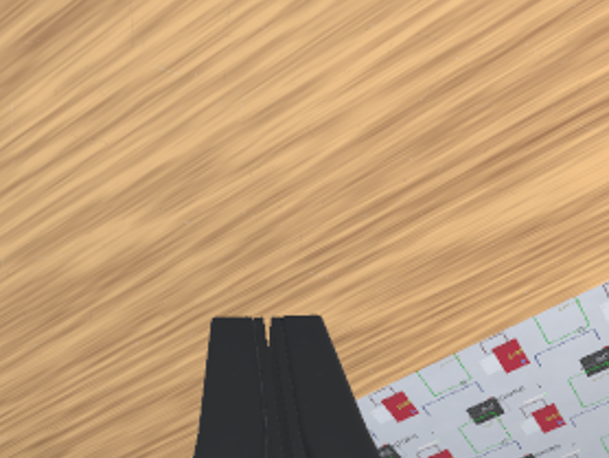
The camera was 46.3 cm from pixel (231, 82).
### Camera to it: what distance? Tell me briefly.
Measured from the camera, pixel (231, 82) is 46.3 cm away.

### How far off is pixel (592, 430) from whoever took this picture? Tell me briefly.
In camera coordinates, pixel (592, 430) has a depth of 230.3 cm.

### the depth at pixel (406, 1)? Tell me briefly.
The camera depth at pixel (406, 1) is 45.8 cm.

